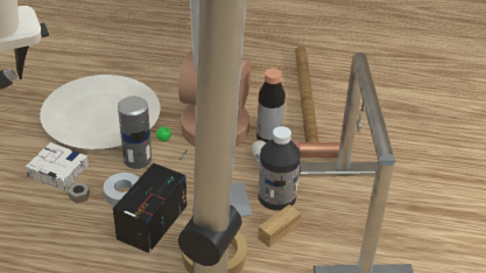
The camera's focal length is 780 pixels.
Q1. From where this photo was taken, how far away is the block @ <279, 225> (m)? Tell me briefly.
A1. Somewhere near 1.29 m.

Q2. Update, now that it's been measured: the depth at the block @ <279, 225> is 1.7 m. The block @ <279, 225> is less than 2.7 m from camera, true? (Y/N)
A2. Y

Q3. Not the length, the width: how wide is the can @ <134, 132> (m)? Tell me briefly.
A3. 0.07 m

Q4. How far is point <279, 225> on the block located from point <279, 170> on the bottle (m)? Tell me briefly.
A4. Straight line: 0.12 m.

